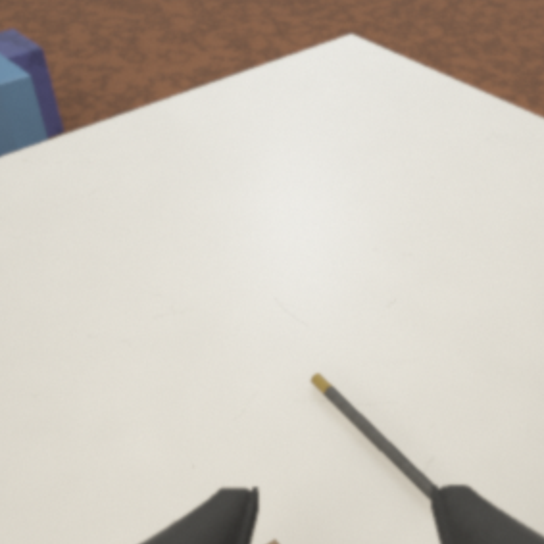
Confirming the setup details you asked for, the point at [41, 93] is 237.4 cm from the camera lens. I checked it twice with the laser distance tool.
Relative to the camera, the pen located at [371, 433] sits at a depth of 46 cm.
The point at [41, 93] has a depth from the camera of 237.4 cm.
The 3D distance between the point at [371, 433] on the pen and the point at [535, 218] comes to 30.3 cm.
